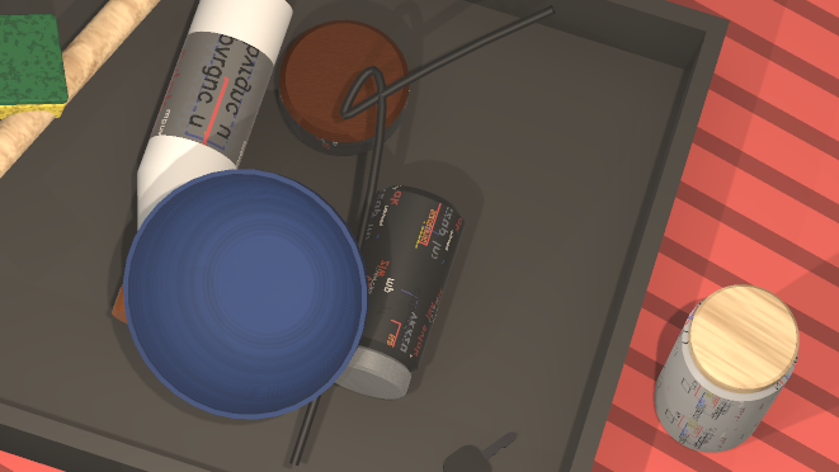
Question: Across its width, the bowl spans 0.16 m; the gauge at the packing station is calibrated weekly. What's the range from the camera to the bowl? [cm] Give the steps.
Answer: Actual span = 16.0 cm (from the question)
Endpoints: (123, 294), (368, 294)
Span in the image = 368 - 123 = 245 px
Focal length ≈ 3150 px
Distance from the camera = focal length · actual span / span in the image = 3150 · 16.0 / 245 = 205.7 cm
